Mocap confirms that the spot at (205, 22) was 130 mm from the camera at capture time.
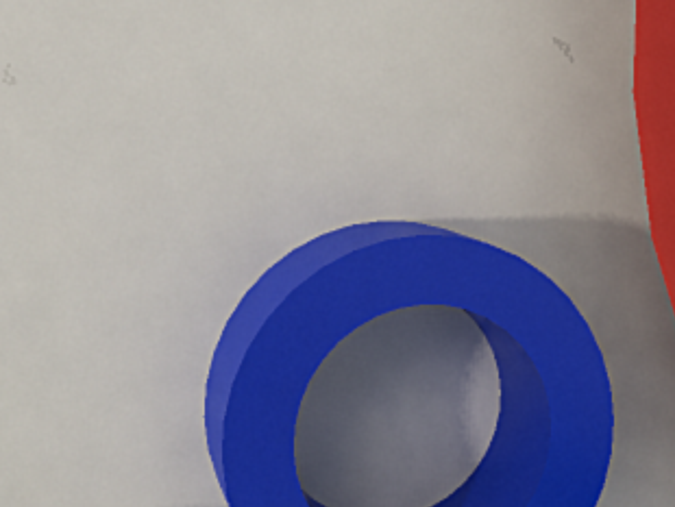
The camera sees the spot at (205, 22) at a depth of 130 mm.
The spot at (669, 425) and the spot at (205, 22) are 68 mm apart.
